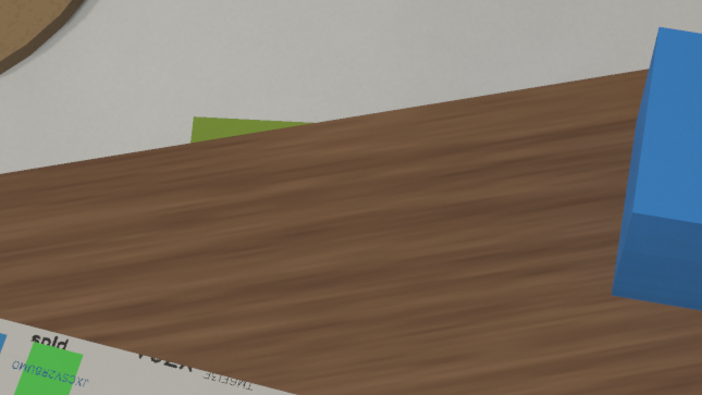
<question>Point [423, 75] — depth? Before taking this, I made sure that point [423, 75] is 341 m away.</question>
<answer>341 m can't be right. It looks like about 341mm.</answer>
